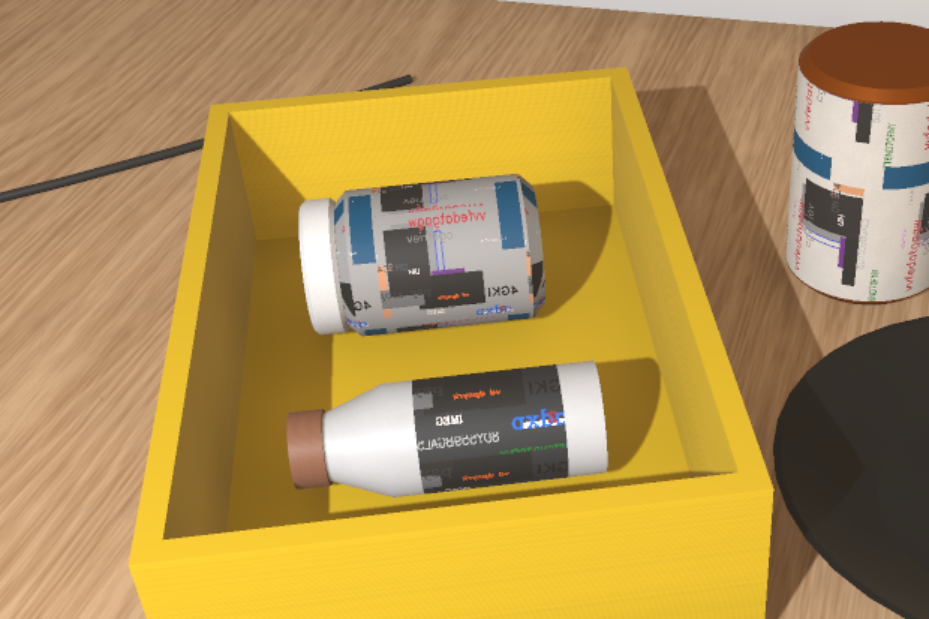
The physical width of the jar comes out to 6.3 cm.
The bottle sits 51.3 cm from the camera.
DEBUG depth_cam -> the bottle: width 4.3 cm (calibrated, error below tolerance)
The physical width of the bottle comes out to 4.3 cm.
